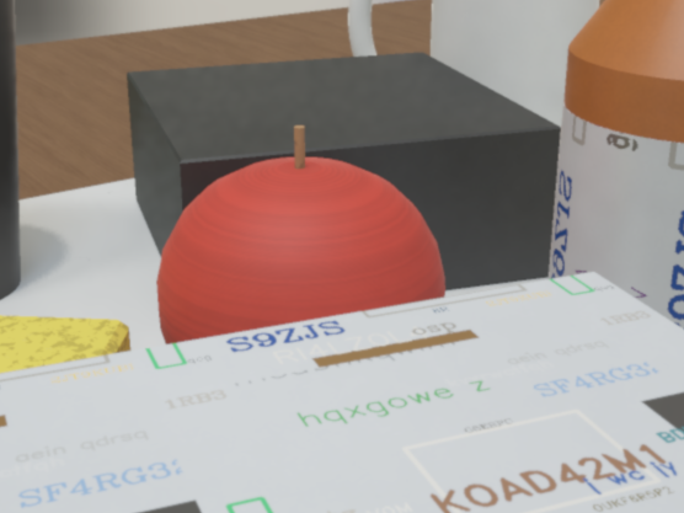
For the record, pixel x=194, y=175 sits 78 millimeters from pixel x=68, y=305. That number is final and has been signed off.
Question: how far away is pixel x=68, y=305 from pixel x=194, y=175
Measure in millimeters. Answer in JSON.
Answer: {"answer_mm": 78}

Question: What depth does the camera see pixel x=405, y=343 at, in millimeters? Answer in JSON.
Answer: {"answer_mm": 185}

